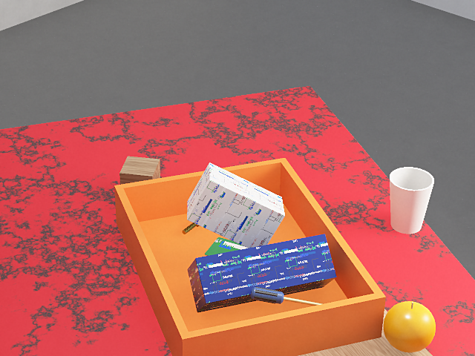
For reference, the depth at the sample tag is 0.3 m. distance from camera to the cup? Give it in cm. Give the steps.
True size ≈ 6.1 cm
Edges: (390, 200), (428, 200)
Apparent size = 428 - 390 = 38 px
Focal length ≈ 1050 px
Depth = focal length · true size / apparent size = 1050 · 6.1 / 38 = 168.6 cm
